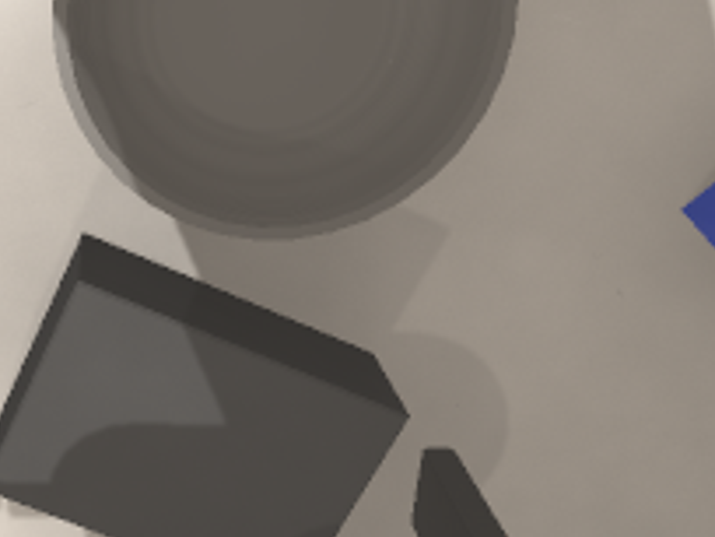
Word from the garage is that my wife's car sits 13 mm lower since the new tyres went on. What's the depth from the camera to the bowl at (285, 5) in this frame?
199 mm.

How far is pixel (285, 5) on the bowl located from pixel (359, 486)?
109 mm.

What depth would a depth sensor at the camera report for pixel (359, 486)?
217 mm.

